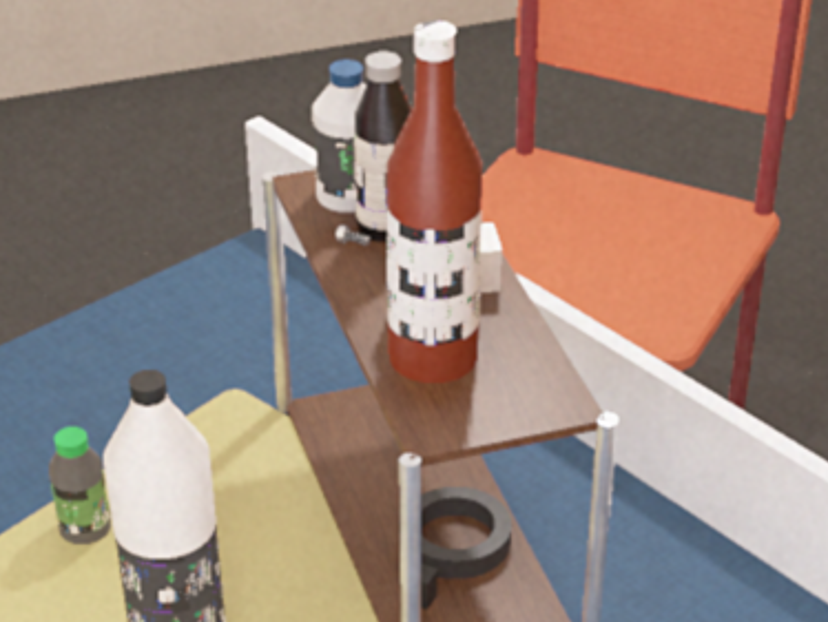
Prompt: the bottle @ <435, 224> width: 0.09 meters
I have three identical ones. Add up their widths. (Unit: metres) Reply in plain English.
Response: That comes to 0.27 meters.

